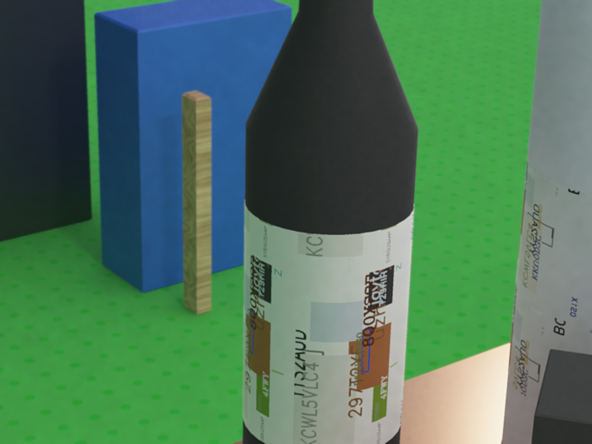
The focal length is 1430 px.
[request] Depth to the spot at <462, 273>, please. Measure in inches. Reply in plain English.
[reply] It's about 106.2 inches away.
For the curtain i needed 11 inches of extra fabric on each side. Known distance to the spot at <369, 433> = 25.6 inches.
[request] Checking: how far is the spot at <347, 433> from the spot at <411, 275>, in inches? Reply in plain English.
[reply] I get 80.5 inches.
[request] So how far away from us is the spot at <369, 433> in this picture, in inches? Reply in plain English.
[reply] 25.6 inches, as you mentioned.
